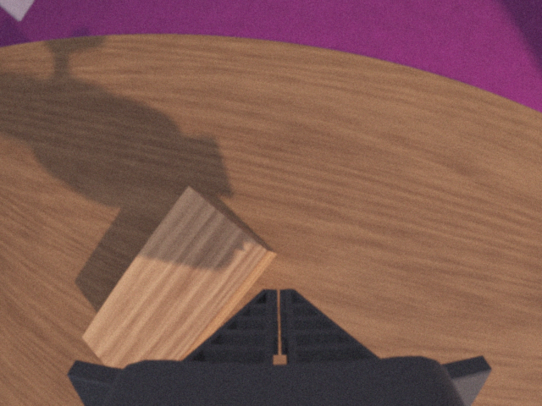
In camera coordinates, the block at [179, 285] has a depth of 13.8 cm.
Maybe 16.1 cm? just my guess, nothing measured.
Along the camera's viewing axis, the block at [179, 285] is 13.8 cm out.
